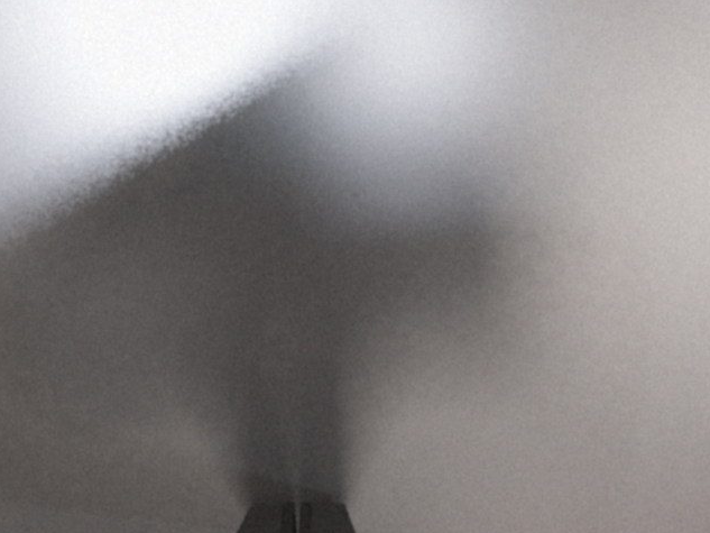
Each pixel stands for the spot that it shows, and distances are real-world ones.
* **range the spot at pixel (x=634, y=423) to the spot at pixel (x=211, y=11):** 3.2 inches.
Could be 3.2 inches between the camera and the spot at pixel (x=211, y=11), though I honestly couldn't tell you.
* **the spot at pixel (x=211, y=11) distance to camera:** 3.1 inches.
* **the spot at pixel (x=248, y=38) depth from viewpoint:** 3.2 inches.
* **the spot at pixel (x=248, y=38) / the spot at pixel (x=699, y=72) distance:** 2 inches.
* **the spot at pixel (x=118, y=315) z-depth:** 3.9 inches.
